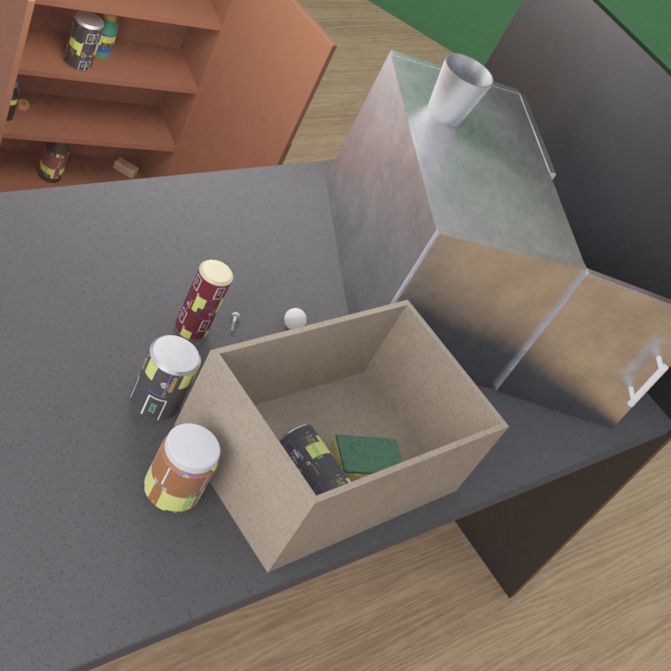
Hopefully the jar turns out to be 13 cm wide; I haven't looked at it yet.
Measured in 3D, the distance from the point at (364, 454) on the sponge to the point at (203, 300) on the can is 34 cm.
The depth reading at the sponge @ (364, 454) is 162 cm.
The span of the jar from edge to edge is 8 cm.
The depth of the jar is 140 cm.
